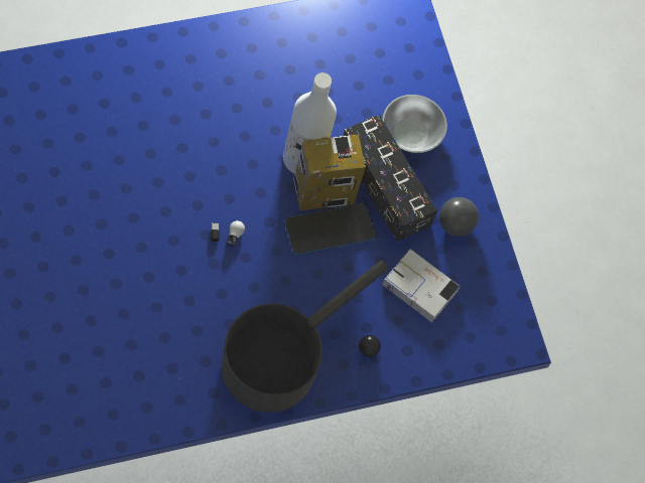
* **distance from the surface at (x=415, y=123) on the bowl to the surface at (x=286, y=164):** 0.3 meters
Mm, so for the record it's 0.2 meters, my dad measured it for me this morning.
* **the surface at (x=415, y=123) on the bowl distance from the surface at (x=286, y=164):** 0.2 meters
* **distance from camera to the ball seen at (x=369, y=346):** 2.6 meters
